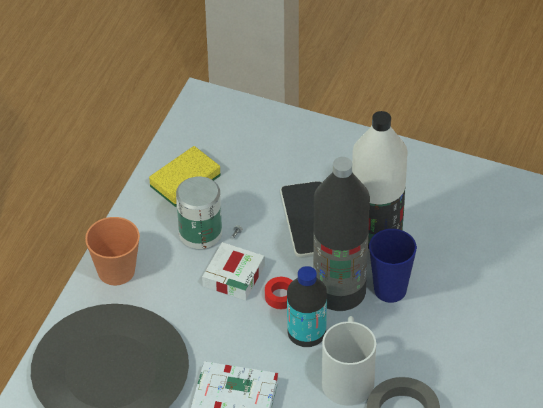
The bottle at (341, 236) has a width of 9 cm.
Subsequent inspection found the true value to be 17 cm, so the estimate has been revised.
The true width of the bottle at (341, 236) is 17 cm.
